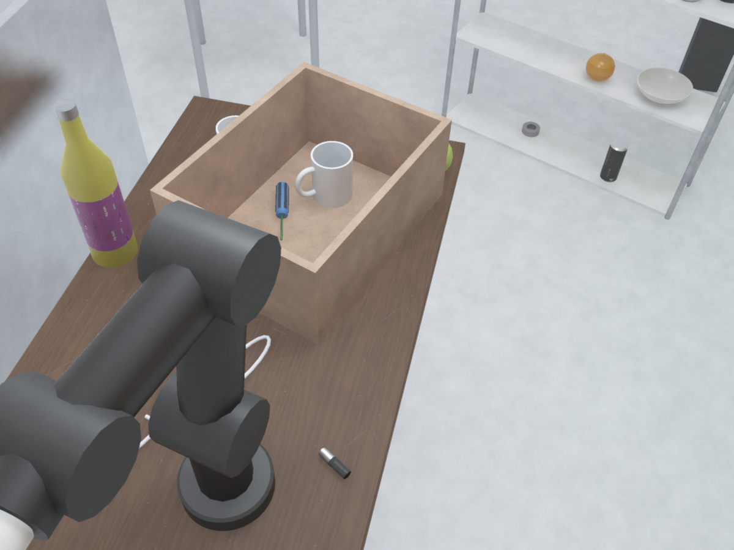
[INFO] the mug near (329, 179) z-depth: 130 centimeters
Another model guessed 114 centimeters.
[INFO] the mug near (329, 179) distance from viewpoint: 130 centimeters
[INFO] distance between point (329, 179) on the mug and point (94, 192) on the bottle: 39 centimeters
